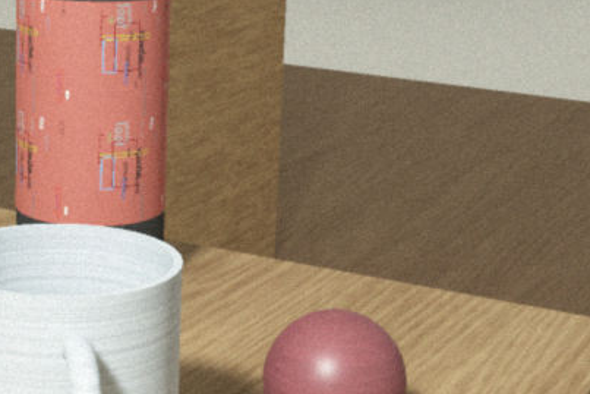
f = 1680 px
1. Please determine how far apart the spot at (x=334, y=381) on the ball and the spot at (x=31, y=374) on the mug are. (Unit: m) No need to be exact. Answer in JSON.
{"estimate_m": 0.13}
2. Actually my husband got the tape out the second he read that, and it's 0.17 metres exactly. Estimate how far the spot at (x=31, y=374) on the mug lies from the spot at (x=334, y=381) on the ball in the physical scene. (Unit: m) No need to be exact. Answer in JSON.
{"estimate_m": 0.17}
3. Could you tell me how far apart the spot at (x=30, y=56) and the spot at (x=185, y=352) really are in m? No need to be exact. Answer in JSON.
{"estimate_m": 0.21}
